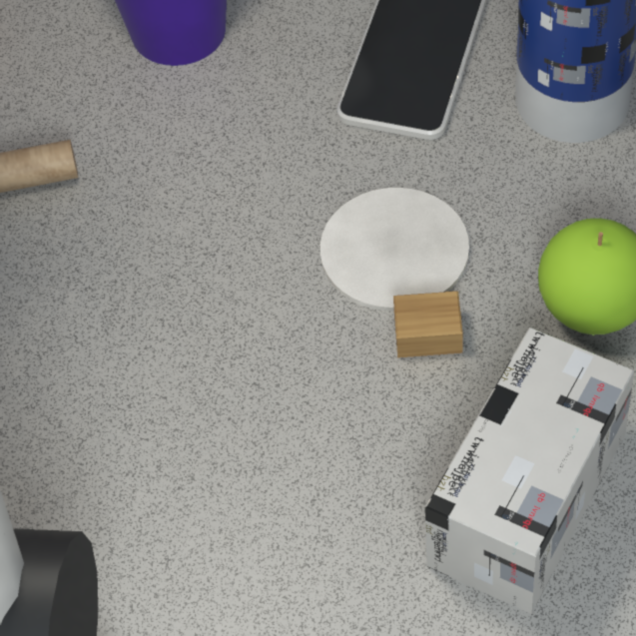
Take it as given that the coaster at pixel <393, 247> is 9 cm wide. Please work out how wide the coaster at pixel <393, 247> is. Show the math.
Actual size: about 9.0 cm (as stated)
There's nothing to calculate: the width is 9.0 cm.
